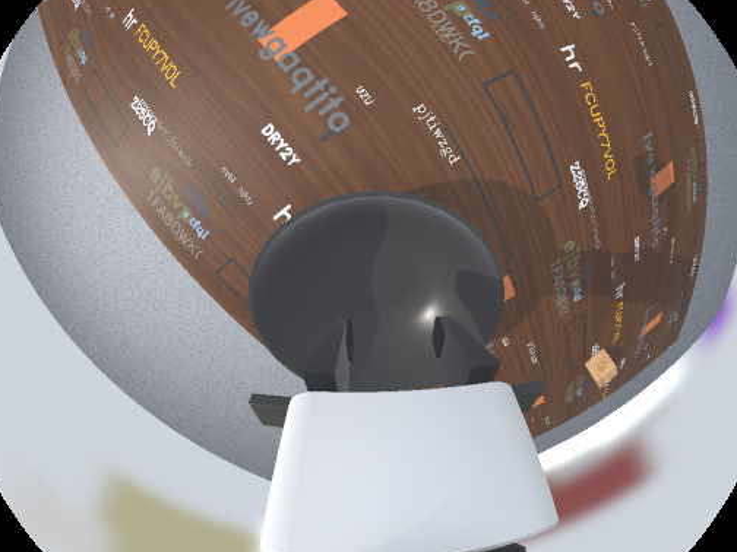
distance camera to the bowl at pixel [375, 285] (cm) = 21.8
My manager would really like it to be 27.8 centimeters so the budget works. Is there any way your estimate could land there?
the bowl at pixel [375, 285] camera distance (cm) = 21.8
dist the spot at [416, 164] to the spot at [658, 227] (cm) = 32
